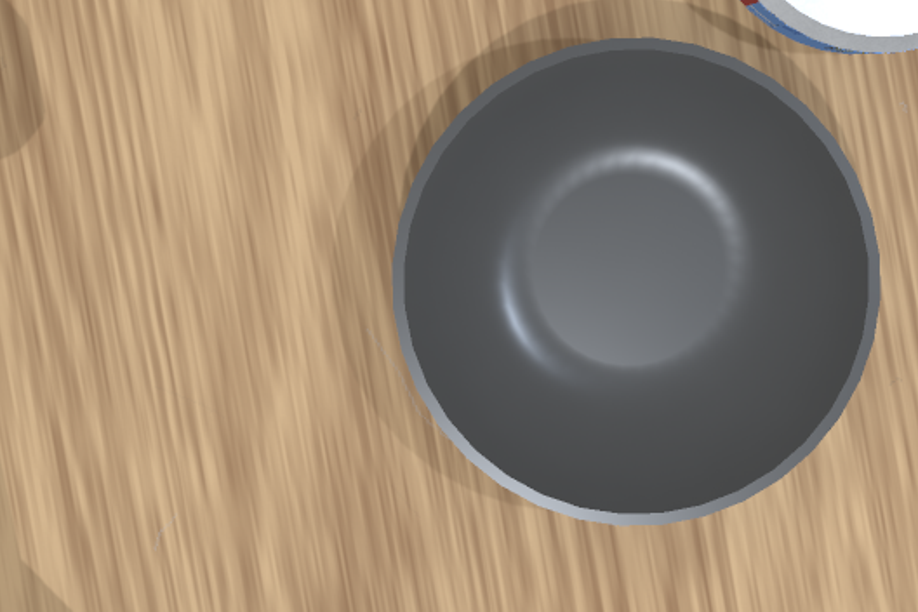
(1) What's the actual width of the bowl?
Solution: 4.8 in.
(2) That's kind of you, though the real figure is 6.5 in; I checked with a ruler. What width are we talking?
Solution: 6.5 in.
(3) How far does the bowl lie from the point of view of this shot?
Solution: 24.1 in.
